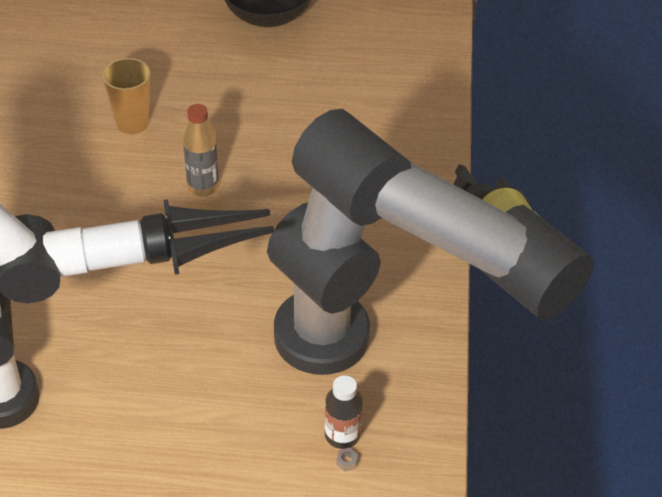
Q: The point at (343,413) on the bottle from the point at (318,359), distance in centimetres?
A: about 13 centimeters
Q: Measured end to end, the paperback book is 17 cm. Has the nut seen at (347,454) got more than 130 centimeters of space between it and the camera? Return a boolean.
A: true
